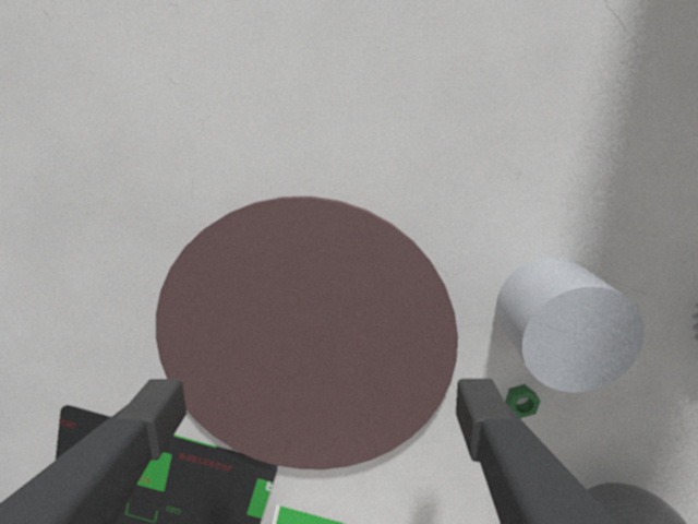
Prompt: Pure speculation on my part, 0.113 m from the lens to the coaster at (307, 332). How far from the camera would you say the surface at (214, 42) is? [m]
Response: 0.122

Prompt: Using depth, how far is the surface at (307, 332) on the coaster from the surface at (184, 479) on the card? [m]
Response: 0.086

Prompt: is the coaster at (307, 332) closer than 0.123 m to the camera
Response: No

